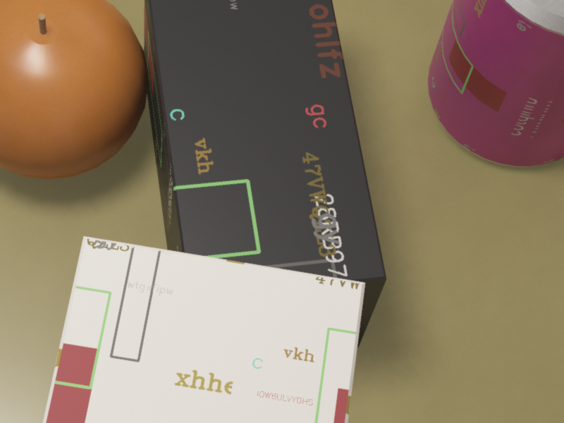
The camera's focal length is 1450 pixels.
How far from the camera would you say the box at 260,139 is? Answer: approx. 520 millimetres
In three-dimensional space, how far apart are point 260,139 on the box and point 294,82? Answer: approx. 27 millimetres
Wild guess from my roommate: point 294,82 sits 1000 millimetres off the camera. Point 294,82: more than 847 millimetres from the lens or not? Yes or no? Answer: no
